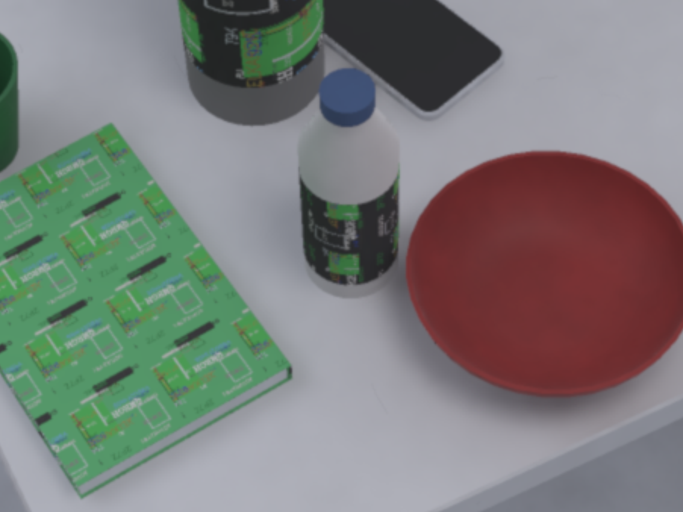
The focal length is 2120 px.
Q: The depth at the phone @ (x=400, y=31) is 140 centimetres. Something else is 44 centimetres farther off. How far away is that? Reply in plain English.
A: Going by the figure you gave, it's 184 centimetres.
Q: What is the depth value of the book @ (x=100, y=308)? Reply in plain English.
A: The book @ (x=100, y=308) sits 128 centimetres from the camera.
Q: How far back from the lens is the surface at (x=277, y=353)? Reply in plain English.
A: The surface at (x=277, y=353) sits 126.2 centimetres from the camera.
